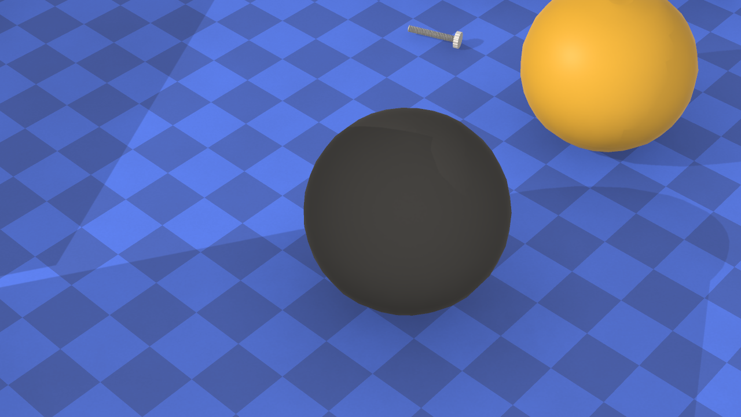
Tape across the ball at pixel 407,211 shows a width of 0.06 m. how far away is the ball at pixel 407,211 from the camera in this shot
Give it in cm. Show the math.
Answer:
Actual span = 6.0 cm (as stated)
Edges: (334, 137), (480, 284)
Span in pixels = √((480 - 334)² + (284 - 137)²) = 207 px
Focal length ≈ 1230 px
Distance = focal length · actual span / span in pixels = 1230 · 6.0 / 207 = 35.7 cm
